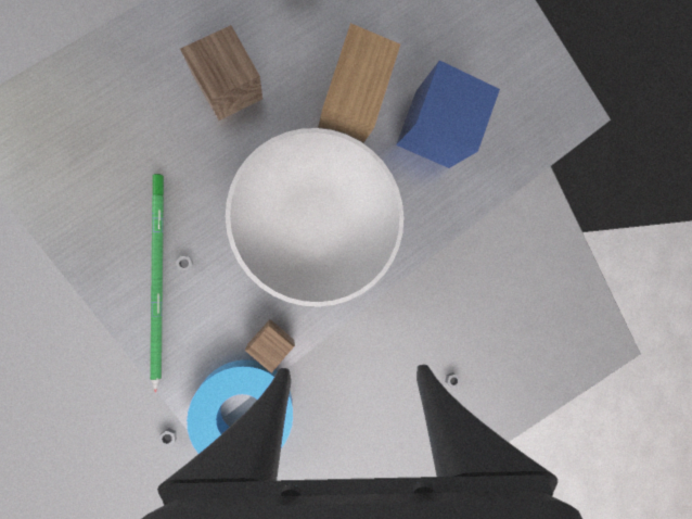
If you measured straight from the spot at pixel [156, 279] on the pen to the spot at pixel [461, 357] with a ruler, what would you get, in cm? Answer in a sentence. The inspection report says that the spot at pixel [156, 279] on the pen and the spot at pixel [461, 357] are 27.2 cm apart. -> No need to estimate: it's 27.2 cm.
